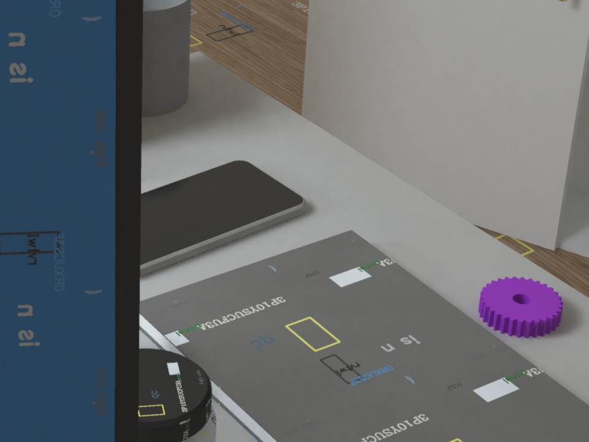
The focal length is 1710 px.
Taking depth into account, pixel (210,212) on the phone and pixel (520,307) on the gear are 21.4 cm apart.
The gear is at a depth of 102.6 cm.
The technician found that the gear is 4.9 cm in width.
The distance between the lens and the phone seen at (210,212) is 112.1 cm.
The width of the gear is 4.9 cm.
